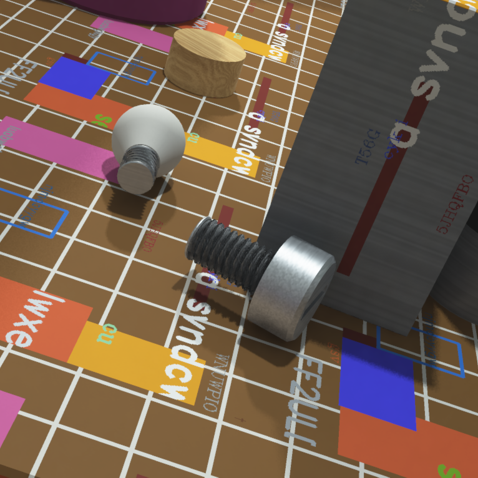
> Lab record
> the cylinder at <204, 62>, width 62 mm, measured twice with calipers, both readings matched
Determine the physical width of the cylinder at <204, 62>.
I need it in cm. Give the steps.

Physical size ≈ 6.2 cm (as stated)
There's nothing to calculate: the width is 6.2 cm.
